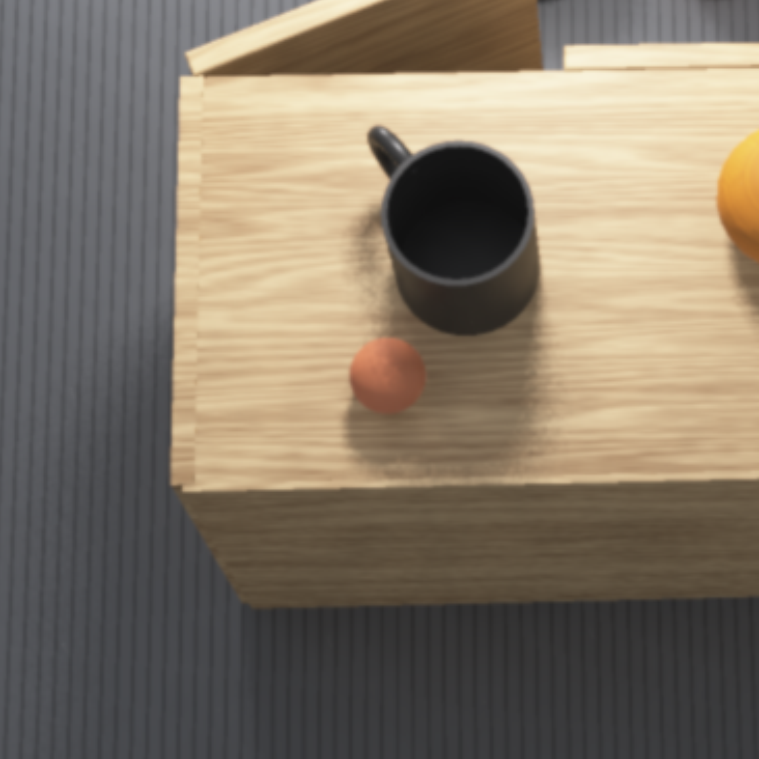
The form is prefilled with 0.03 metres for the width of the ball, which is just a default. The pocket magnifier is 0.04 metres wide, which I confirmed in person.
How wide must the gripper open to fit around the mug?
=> 0.08 metres
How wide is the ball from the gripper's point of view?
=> 0.04 metres
